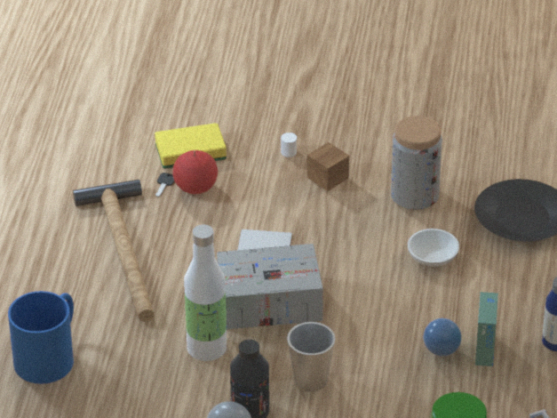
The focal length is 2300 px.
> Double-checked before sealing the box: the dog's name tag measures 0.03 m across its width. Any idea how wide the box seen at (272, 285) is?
Close to 0.14 m.
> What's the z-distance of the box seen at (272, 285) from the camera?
The depth is 3.47 m.
